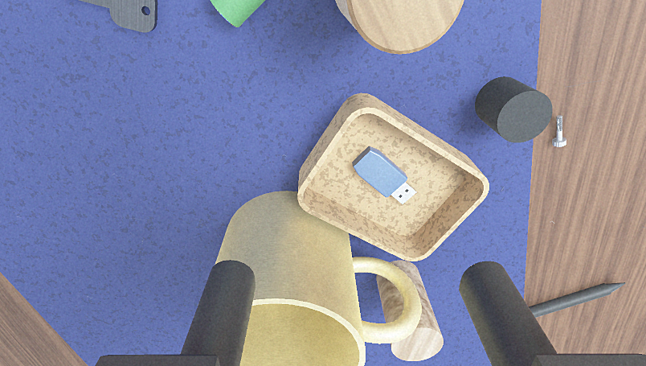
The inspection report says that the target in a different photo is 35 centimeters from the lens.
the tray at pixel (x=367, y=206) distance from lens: 23 centimeters.
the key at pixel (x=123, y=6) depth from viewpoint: 17 centimeters.
